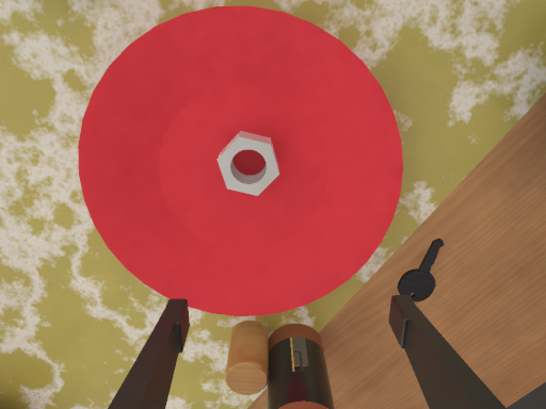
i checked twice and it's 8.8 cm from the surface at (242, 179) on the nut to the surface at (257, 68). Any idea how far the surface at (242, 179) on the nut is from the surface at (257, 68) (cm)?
Straight line: 8.8 centimeters.
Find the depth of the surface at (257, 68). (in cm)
It's 30.2 centimeters away.
